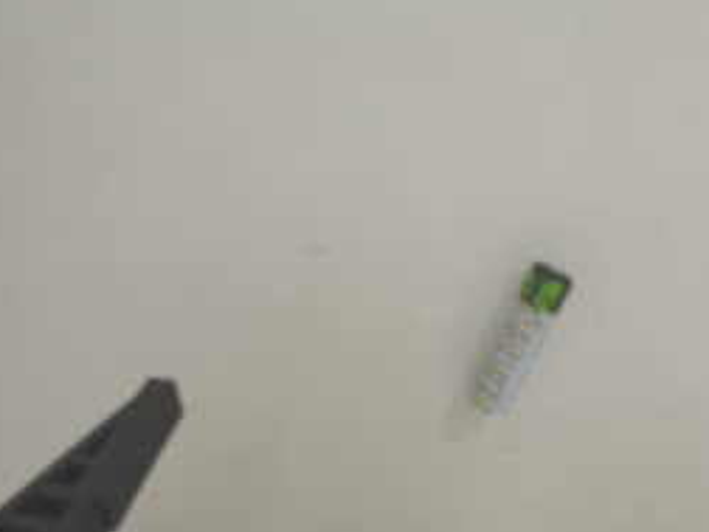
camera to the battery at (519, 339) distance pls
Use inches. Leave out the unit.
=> 10.5
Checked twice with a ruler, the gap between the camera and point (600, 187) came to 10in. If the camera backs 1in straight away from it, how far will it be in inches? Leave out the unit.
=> 11
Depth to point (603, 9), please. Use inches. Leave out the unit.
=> 9.1
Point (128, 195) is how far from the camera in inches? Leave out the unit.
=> 10
